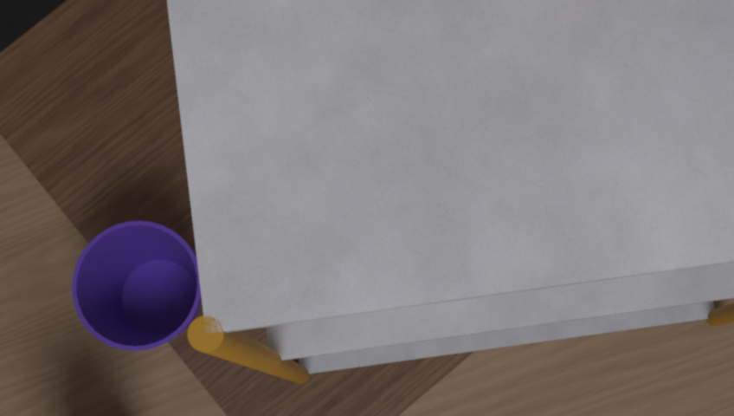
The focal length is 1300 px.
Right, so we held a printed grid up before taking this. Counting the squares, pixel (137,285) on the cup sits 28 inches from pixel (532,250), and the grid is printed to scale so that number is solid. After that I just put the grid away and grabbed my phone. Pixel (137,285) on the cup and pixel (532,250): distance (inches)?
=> 28 inches
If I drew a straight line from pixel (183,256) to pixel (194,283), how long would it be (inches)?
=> 2 inches
